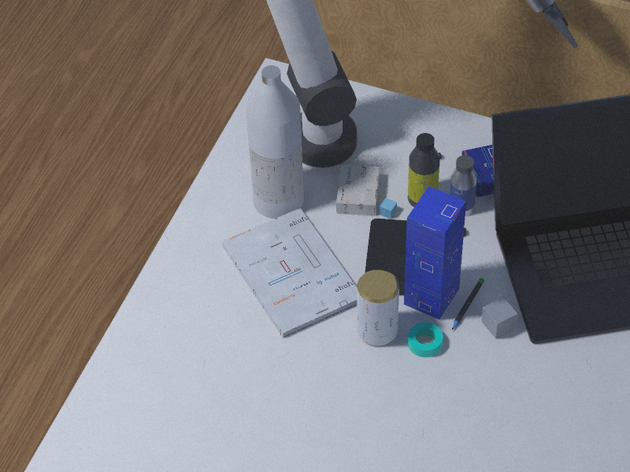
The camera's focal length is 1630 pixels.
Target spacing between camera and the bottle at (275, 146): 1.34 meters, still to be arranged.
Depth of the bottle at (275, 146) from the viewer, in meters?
2.65
